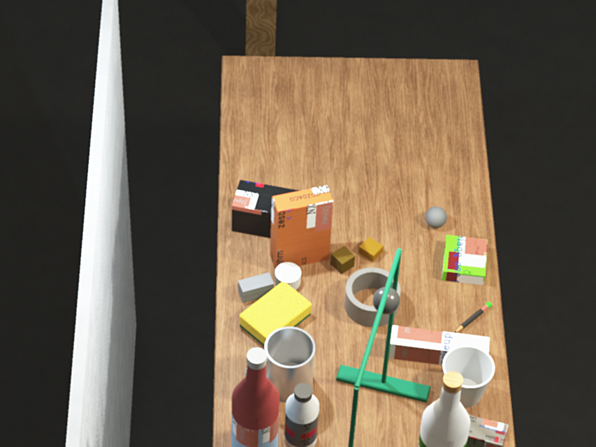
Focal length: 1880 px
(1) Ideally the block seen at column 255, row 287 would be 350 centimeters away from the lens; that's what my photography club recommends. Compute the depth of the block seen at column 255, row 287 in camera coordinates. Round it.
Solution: 331 centimeters.
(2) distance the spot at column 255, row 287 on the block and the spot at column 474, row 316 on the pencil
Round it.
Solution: 39 centimeters.
